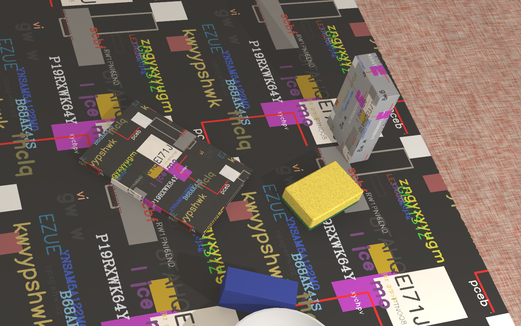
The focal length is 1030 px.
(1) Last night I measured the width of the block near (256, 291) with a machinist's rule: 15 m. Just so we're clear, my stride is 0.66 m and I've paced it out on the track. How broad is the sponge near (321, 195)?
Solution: approximately 0.08 m
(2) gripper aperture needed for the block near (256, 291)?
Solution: Roughly 0.06 m. The 15 m figure must have the wrong number or unit.
